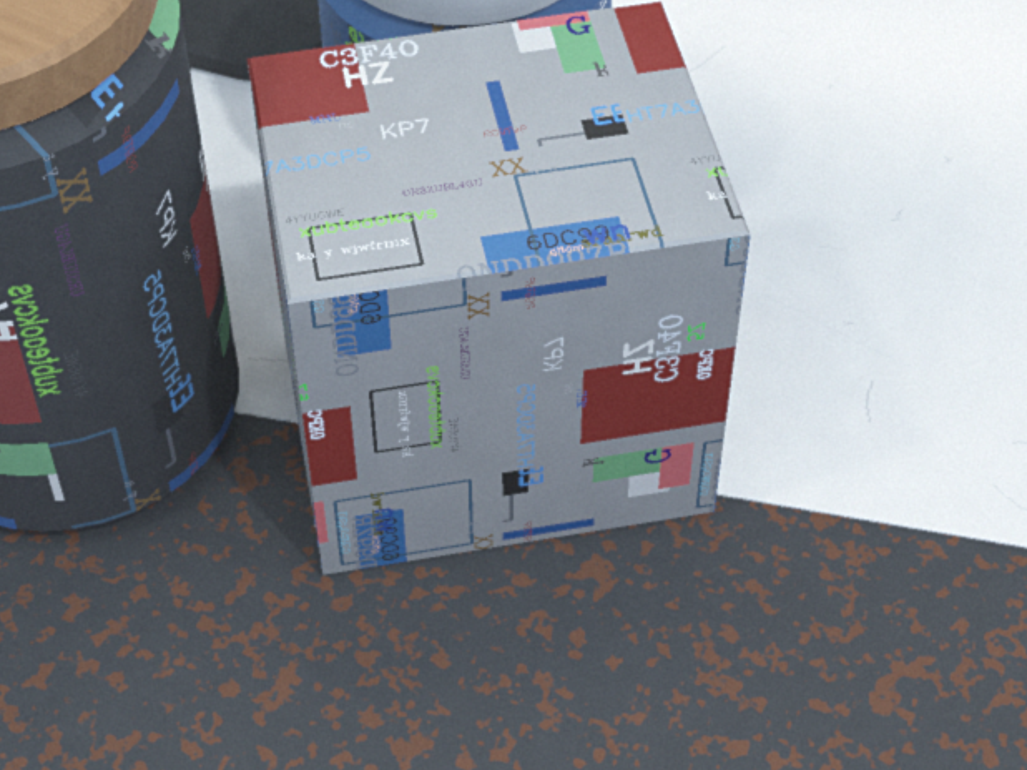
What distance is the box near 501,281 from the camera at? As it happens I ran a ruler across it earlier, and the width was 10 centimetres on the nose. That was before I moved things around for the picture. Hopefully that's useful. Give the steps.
Physical size: about 10.0 cm (as stated)
Opposite edges: (283, 316), (747, 250)
Size in the image = sqrt((747 - 283)^2 + (316 - 250)^2) = 469 px
Focal length: about 2000 px
Distance = focal length * physical size / size in the image = 2000 * 10.0 / 469 = 42.6 cm
